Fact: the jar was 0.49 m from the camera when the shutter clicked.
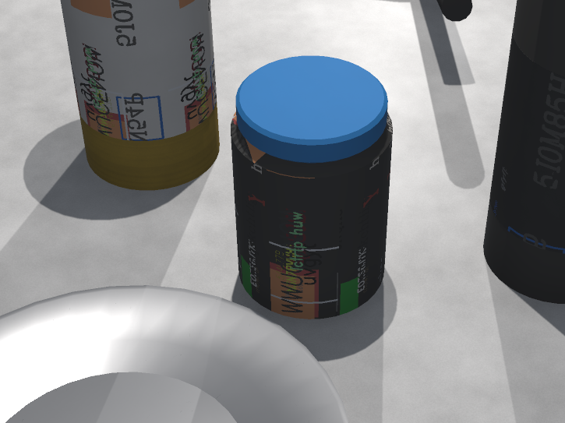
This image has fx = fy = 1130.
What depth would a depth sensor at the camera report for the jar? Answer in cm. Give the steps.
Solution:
Depth ~ 49.0 cm (given)
Answer: 49.0 cm
